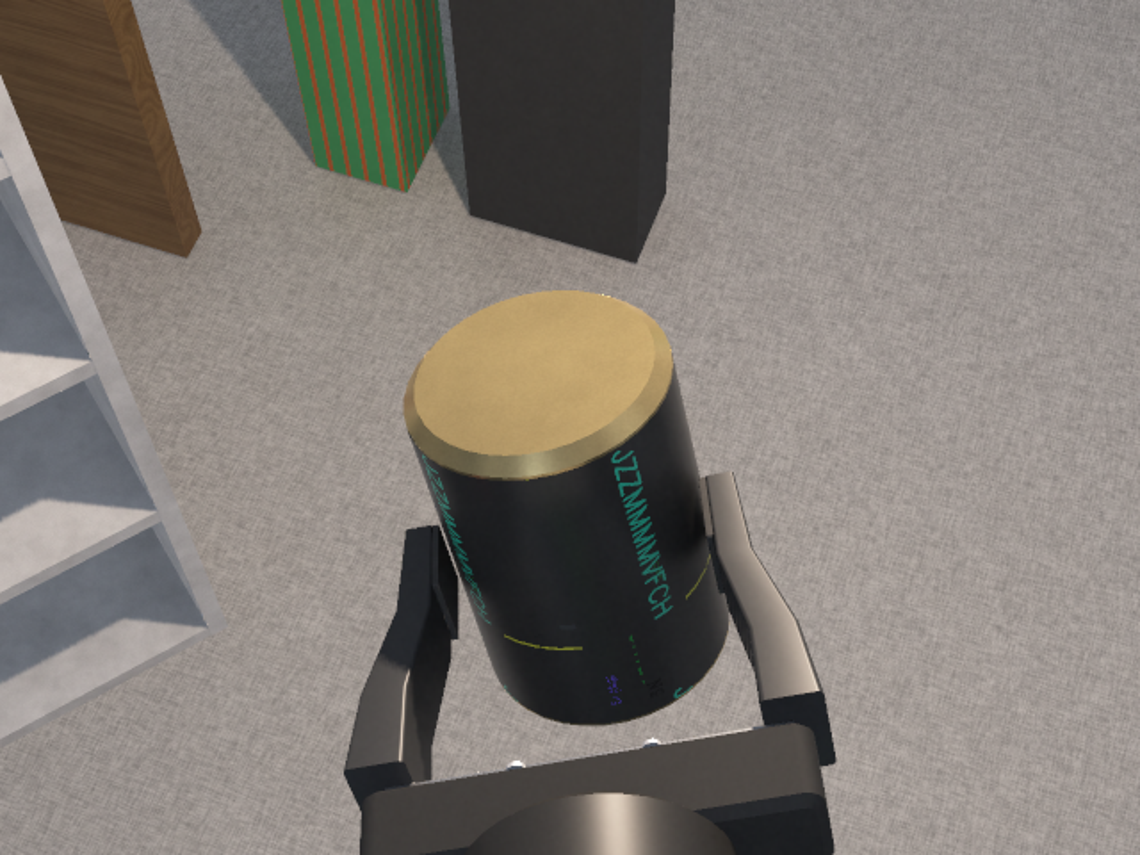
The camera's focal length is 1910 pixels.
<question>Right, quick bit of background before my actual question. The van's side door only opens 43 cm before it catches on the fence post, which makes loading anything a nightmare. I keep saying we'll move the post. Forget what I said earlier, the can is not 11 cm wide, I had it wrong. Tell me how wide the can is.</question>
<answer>7 cm.</answer>
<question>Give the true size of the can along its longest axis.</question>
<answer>13 cm.</answer>
